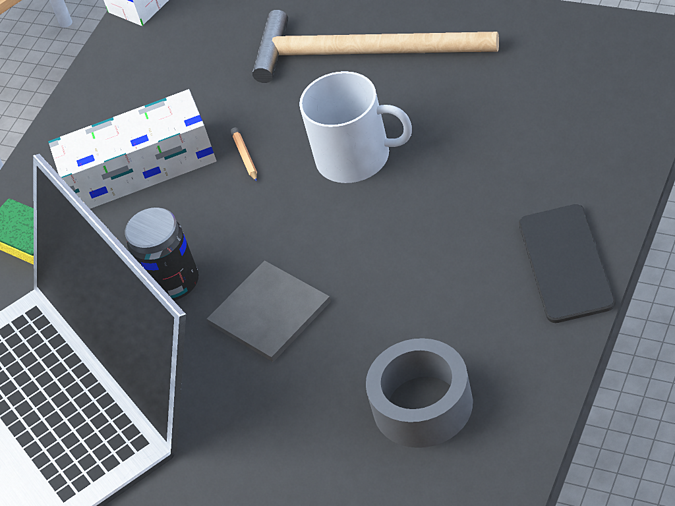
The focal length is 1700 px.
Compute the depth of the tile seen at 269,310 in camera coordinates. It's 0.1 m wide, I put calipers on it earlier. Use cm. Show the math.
True size = 10.0 cm (from the question)
Edge pixels: (238, 341), (298, 279)
Size in the image = sqrt((298 - 238)^2 + (341 - 279)^2) = 86 px
Depth = focal length * true size / size in the image = 1700 * 10.0 / 86 = 197.7 cm
